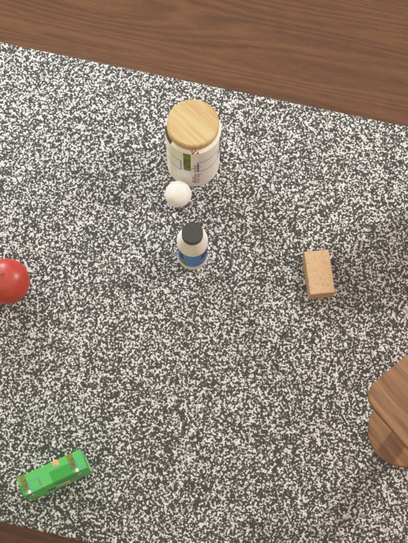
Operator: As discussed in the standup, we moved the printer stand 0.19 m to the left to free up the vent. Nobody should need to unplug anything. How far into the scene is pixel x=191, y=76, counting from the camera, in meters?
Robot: 2.23
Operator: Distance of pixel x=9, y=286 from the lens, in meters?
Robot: 1.3
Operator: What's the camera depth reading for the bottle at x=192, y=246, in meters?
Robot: 1.29
